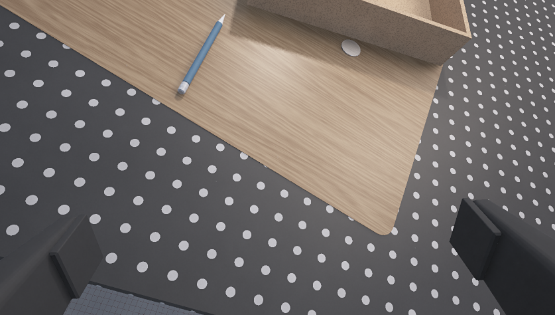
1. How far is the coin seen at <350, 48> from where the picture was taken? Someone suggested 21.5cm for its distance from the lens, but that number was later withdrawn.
38.2cm
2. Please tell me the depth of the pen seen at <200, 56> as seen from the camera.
31.1cm
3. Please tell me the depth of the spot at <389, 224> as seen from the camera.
30.3cm
